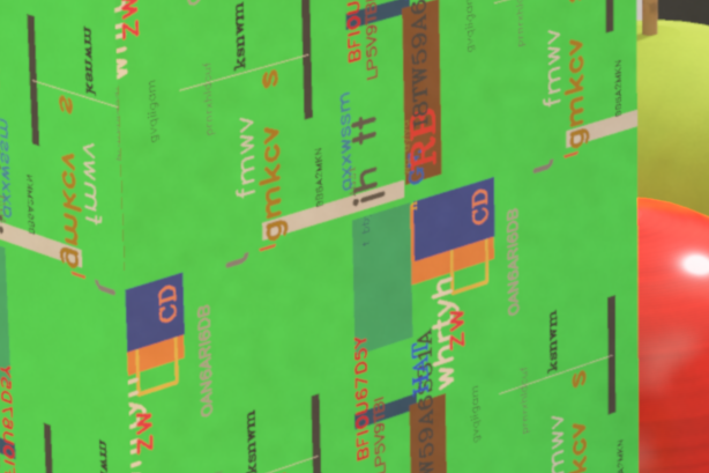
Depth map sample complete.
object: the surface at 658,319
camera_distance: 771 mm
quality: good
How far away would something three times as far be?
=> 2313 mm
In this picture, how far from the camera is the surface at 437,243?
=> 695 mm
